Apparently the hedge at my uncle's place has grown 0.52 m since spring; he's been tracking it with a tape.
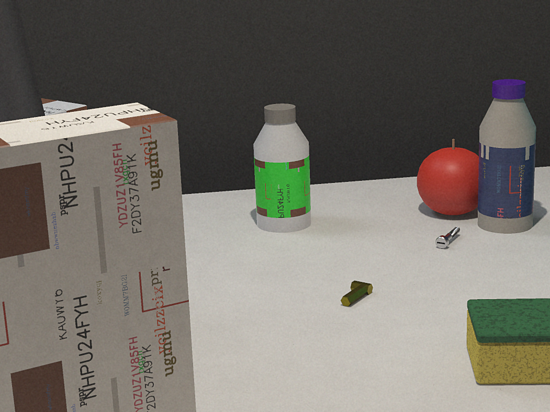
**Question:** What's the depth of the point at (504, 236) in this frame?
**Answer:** 1.019 m

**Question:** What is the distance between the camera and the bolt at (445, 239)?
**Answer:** 0.987 m

